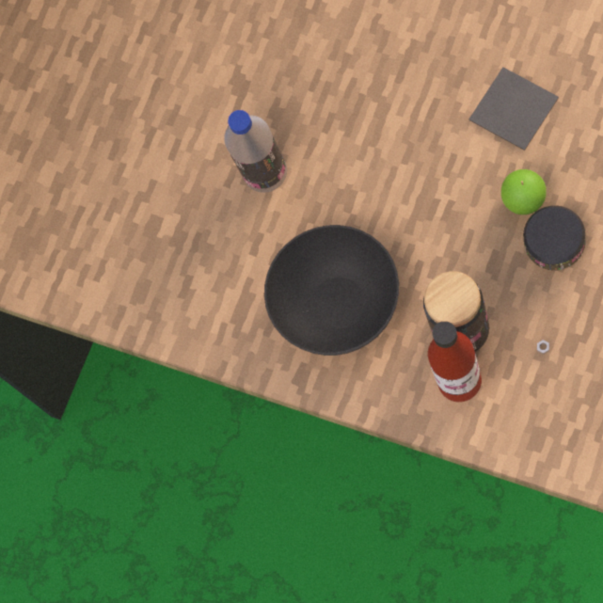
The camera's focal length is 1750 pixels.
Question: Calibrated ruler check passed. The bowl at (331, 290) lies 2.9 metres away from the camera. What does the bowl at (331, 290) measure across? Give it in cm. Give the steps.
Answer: Depth ≈ 290.0 cm (as stated)
Edges: (264, 290), (398, 290)
Size in the image = 398 - 264 = 134 px
Real size = depth × size in the image / focal length = 290.0 × 134 / 1750 = 22.2 cm
